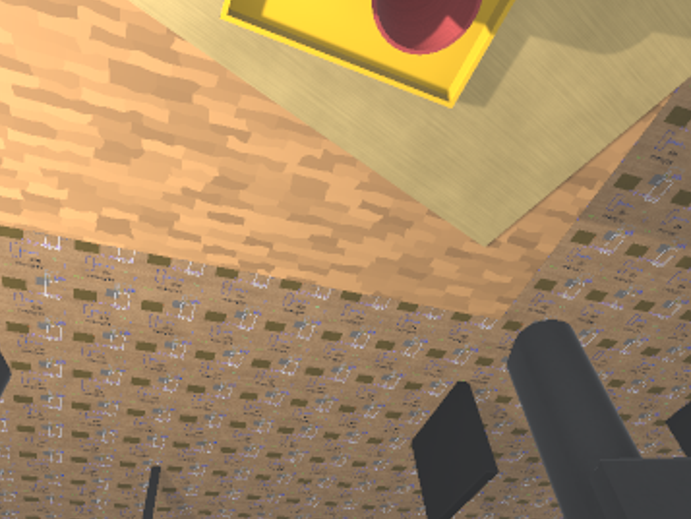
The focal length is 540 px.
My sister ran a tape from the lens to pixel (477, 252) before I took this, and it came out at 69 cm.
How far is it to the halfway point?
34.5 cm.
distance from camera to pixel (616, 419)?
10.6 cm.
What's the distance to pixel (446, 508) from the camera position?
223.9 cm.
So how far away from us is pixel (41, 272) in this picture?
174.8 cm.
